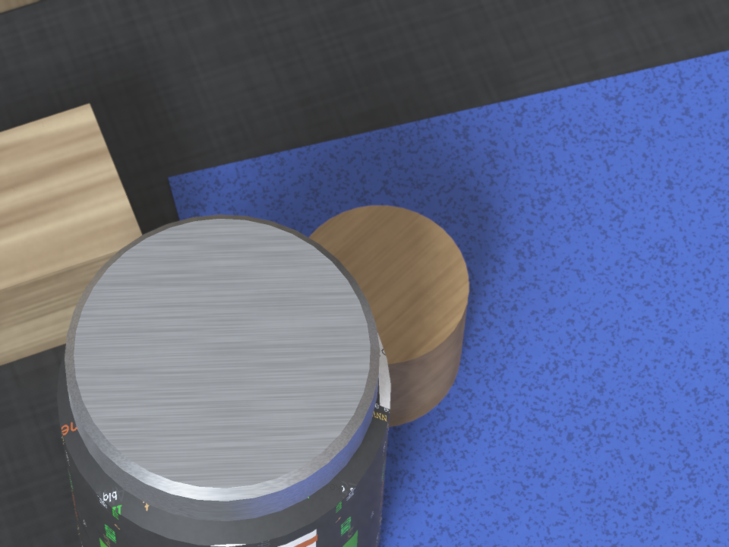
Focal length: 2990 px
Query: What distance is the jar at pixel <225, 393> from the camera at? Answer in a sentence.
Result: That's 61.1 centimetres.
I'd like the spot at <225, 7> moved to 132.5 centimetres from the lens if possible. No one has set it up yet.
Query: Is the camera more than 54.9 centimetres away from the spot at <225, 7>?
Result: yes
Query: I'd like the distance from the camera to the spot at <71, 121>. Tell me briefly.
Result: 70.8 centimetres, roughly.
